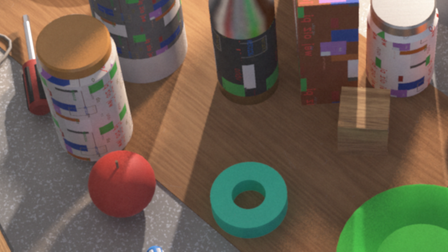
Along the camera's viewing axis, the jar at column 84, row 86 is 46.7 in out.
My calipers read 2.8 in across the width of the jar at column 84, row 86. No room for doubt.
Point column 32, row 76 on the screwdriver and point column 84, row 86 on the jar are 6.1 in apart.
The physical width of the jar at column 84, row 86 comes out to 2.8 in.
